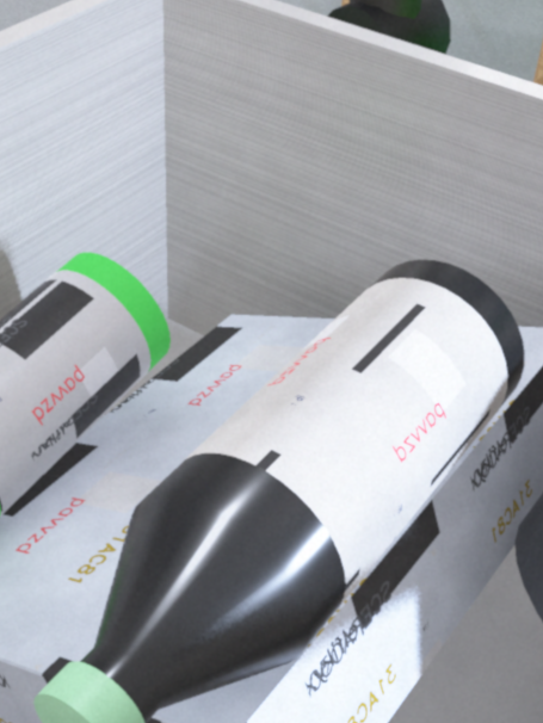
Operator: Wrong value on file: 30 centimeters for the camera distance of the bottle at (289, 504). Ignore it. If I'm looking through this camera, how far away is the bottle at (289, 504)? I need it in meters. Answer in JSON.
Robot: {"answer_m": 0.32}
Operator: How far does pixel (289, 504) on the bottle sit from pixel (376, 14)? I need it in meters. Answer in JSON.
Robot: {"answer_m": 0.441}
